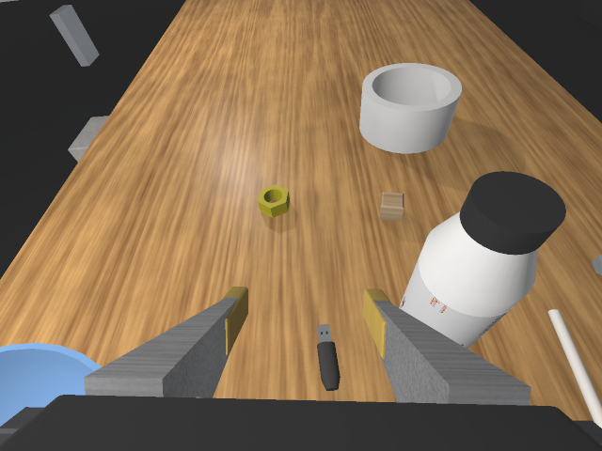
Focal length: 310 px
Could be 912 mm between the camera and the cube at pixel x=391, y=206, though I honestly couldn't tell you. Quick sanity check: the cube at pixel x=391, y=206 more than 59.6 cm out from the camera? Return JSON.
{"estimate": false}
